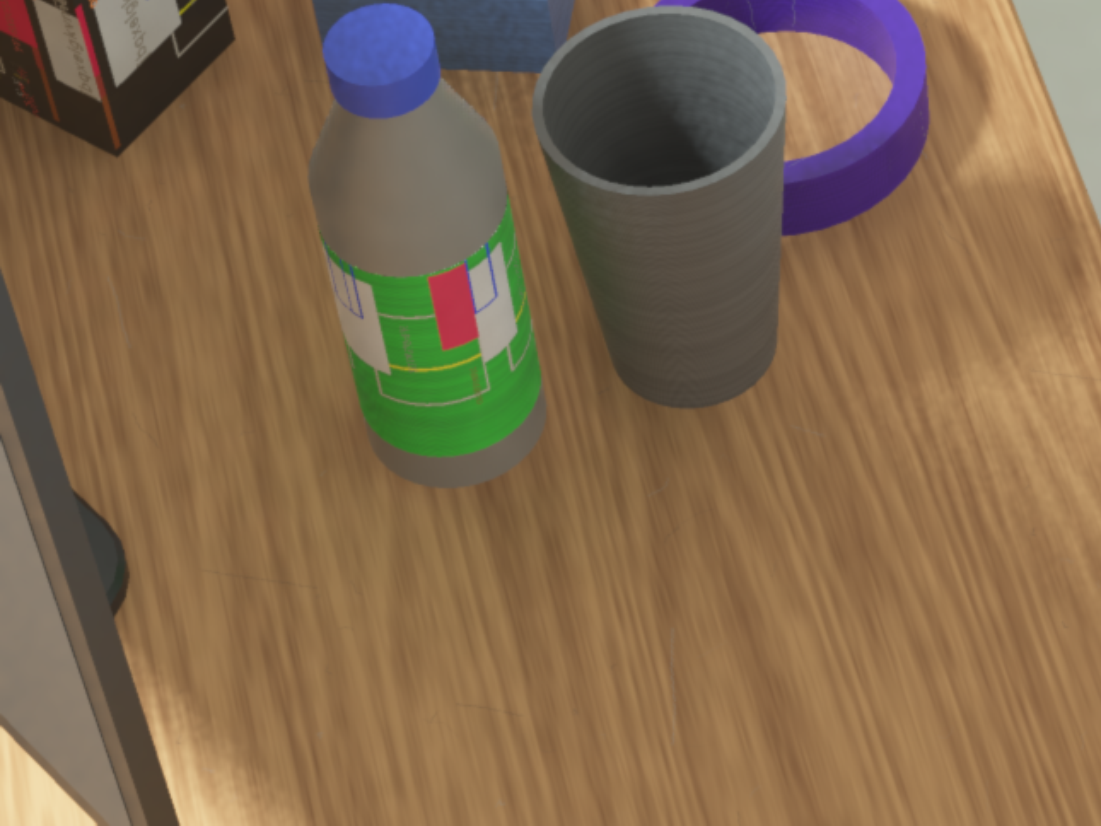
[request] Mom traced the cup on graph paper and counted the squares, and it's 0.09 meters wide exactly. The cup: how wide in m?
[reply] 0.09
